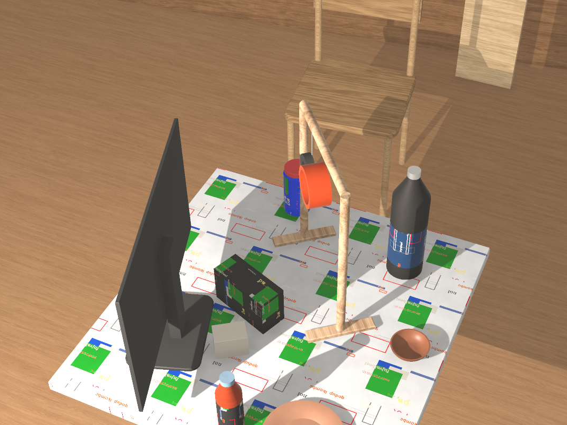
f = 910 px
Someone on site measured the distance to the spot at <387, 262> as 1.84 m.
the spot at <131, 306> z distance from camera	1.42 m.
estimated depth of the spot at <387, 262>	1.84 m.
